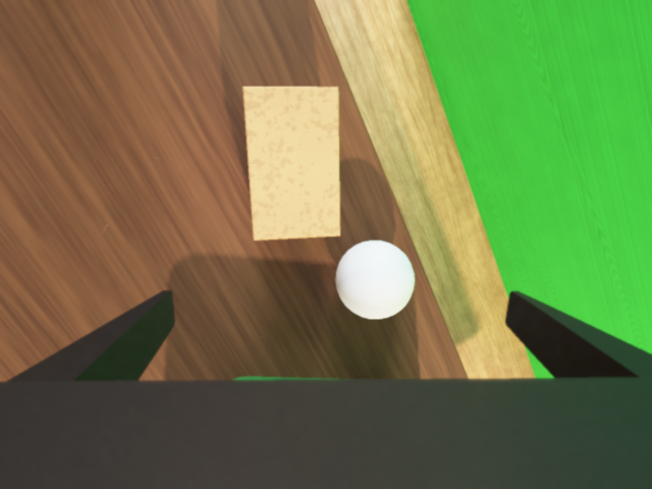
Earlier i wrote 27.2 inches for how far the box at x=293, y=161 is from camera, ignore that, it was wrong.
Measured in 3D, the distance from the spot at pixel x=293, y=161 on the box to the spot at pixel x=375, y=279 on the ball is 3.6 inches.
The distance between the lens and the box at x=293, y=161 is 8.4 inches.
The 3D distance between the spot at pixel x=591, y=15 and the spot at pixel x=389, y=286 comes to 18.6 inches.
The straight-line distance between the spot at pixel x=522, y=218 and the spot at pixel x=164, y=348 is 30.4 inches.
